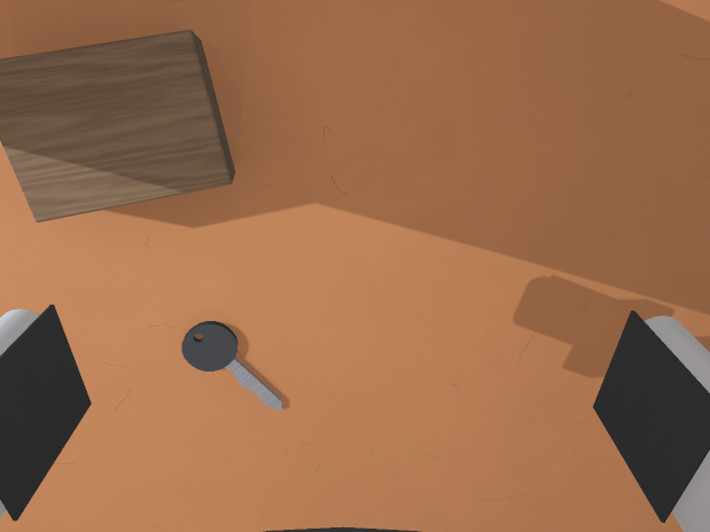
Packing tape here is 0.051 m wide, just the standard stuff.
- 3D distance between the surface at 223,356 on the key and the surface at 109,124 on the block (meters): 0.1
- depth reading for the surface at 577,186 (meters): 0.2
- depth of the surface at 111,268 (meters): 0.17
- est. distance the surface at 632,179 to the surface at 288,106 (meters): 0.15
